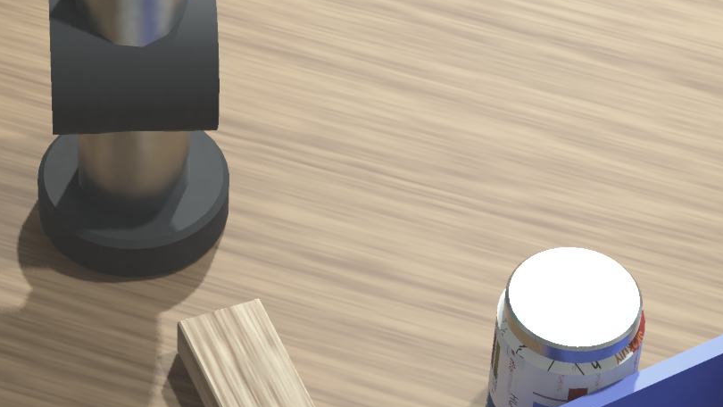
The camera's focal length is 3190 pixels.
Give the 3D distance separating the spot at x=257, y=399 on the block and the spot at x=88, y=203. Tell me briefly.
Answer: Around 0.19 m, point to point.
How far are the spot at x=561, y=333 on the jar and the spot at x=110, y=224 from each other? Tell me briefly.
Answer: Estimated: 0.32 m.
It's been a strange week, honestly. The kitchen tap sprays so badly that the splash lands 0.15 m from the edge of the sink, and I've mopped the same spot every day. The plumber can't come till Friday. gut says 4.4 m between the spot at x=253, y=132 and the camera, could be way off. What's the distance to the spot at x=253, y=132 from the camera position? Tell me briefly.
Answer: I'd estimate 2.13 m.
